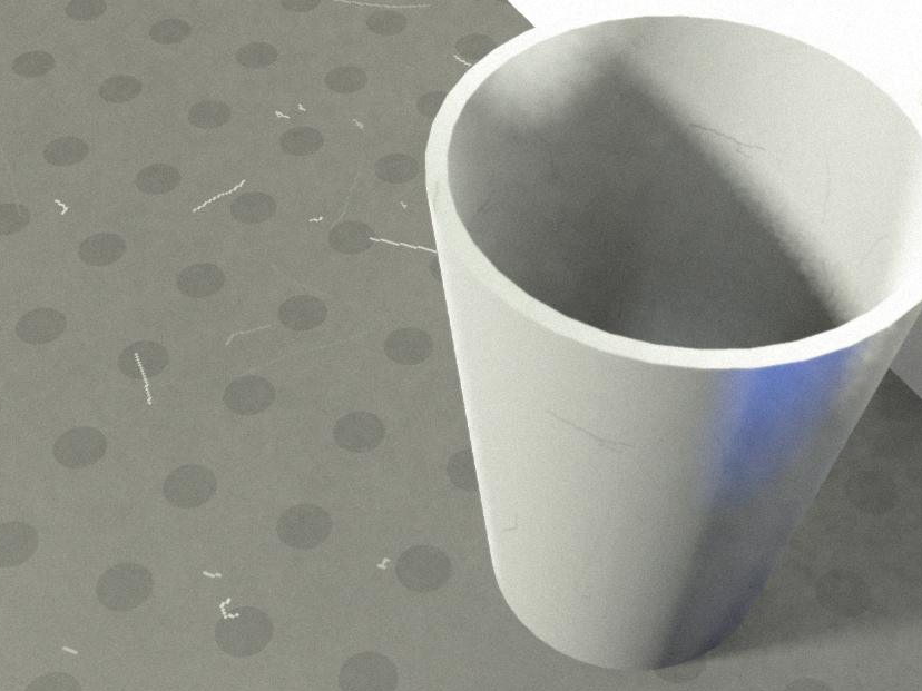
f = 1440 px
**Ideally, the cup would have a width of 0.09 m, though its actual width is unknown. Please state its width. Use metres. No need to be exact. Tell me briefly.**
Somewhere near 0.07 m.

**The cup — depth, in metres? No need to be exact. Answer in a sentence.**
The depth is 0.25 m.

